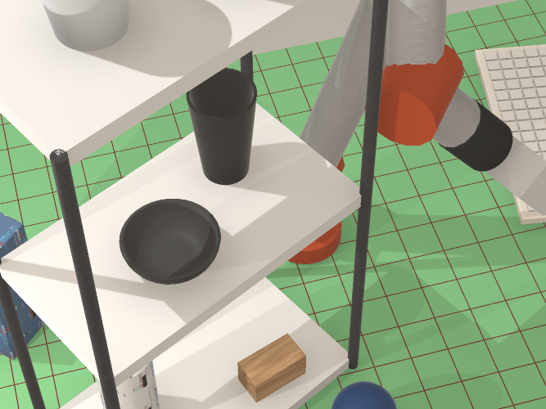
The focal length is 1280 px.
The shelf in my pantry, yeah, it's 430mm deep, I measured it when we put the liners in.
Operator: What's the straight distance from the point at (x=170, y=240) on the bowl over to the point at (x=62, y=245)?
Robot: The straight-line distance between the point at (x=170, y=240) on the bowl and the point at (x=62, y=245) is 102mm.
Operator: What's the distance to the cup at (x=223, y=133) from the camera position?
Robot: The cup at (x=223, y=133) sits 1175mm from the camera.
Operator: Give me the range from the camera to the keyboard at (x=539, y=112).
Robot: The keyboard at (x=539, y=112) is at a depth of 1710mm.
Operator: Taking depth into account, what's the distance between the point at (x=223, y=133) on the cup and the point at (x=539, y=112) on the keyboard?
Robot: The 3D distance between the point at (x=223, y=133) on the cup and the point at (x=539, y=112) on the keyboard comes to 670mm.
